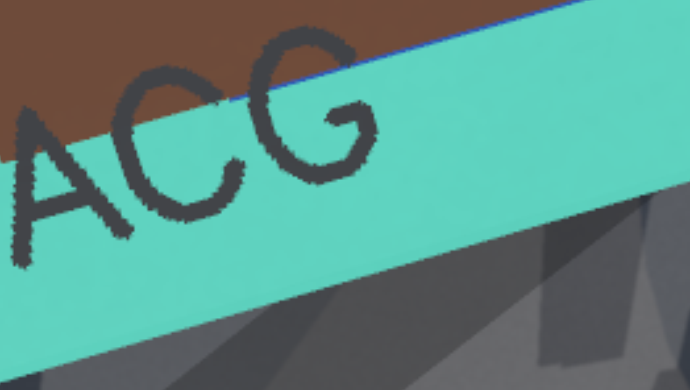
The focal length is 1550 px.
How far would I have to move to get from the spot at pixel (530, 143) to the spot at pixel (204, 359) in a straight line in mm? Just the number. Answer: 63
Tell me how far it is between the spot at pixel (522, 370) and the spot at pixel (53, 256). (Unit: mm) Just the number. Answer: 67
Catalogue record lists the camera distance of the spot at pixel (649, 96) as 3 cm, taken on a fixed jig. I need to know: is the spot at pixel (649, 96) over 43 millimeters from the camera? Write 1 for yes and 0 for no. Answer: 0
